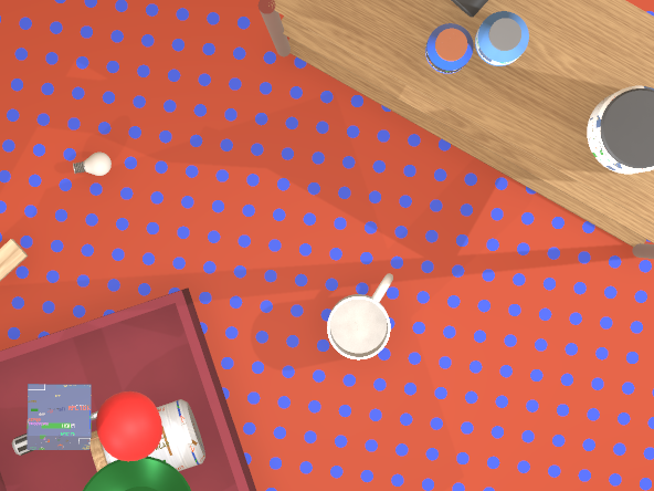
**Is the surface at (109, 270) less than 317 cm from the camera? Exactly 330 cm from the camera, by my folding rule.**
No.

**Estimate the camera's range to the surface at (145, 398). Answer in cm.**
About 316 cm.

